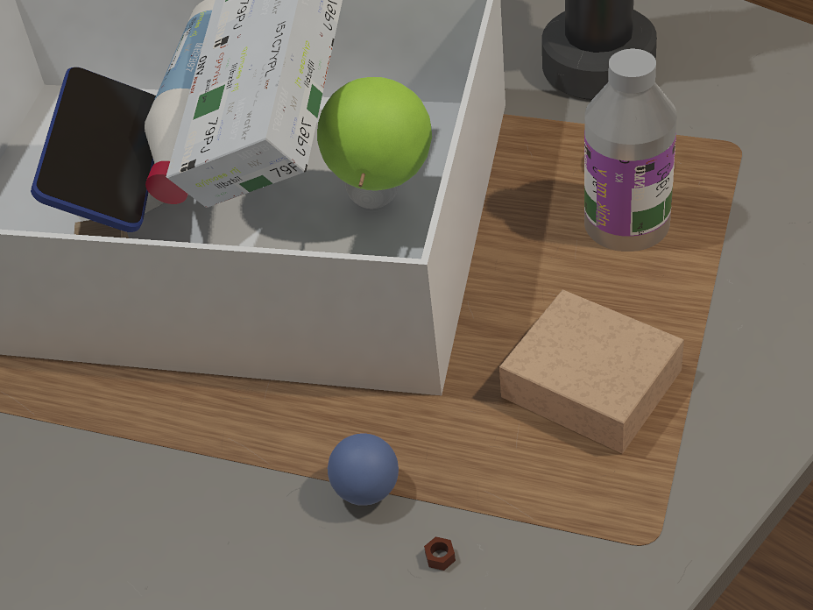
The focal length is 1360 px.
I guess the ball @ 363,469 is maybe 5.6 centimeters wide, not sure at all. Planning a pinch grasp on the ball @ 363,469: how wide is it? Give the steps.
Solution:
Distance from the camera ≈ 80.8 cm
Endpoints: (331, 453), (395, 485)
Size in pixels = √((395 − 331)² + (485 − 453)²) = 72 px
Real size = distance from the camera × size in pixels / focal length = 80.8 × 72 / 1360 = 4.3 cm
